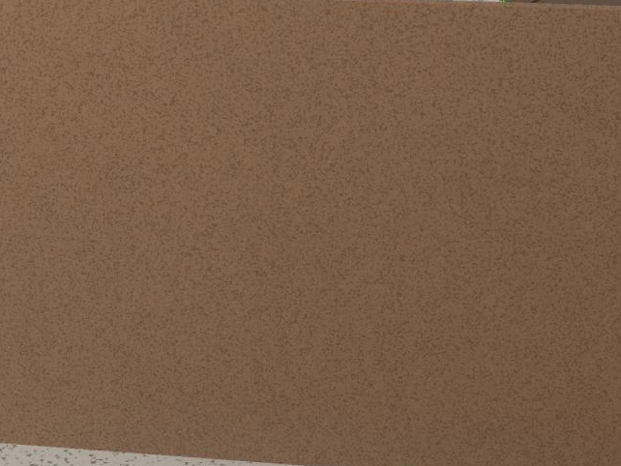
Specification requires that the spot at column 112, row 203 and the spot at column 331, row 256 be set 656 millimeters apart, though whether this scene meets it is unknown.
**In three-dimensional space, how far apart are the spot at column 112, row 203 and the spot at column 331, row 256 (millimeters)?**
98

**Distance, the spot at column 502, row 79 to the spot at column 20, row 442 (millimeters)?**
289

